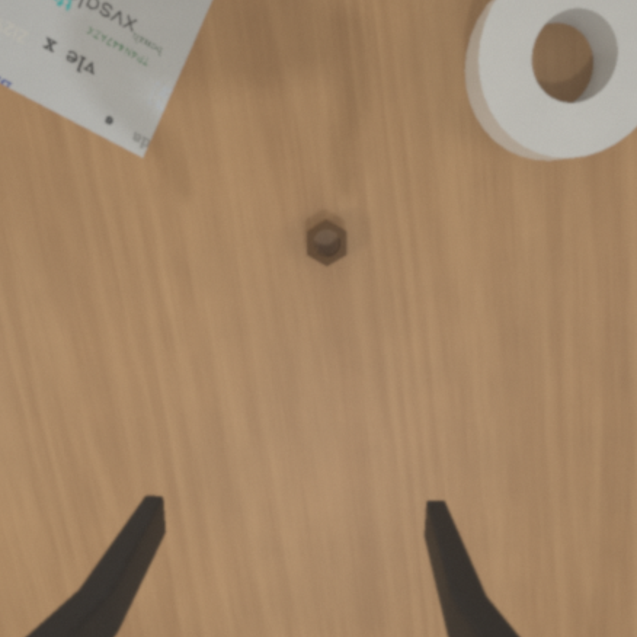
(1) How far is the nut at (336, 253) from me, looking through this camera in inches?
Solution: 9.6 inches
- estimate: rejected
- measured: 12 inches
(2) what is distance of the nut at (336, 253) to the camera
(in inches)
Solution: 12 inches
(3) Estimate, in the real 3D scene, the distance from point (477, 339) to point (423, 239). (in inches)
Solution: 2.5 inches
